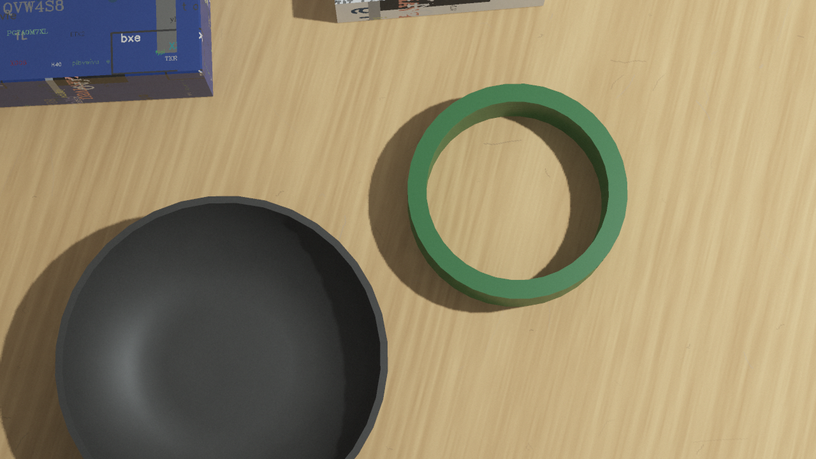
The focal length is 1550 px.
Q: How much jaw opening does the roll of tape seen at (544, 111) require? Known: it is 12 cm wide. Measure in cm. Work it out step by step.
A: True size = 12.0 cm (as stated)
So the width is 12.0 cm.
